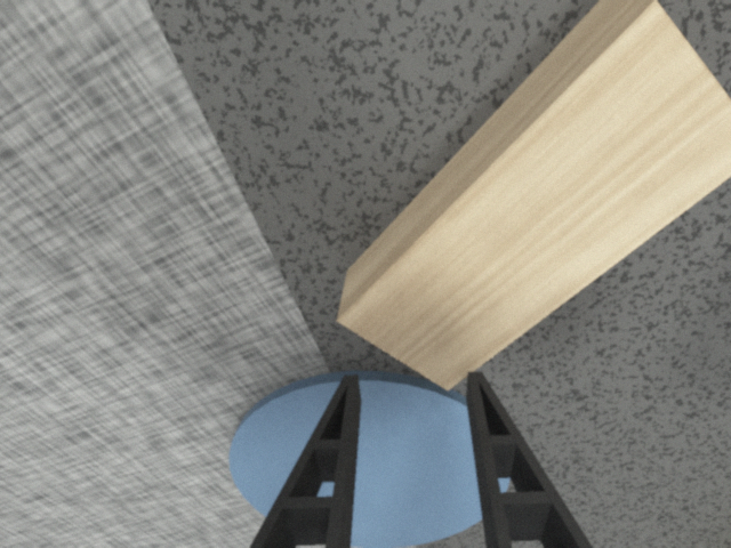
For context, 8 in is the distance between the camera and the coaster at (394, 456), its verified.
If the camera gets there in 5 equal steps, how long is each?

1.6 in.

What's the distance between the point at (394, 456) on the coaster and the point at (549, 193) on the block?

Roughly 5.7 in.

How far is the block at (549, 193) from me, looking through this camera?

Roughly 4.1 in.

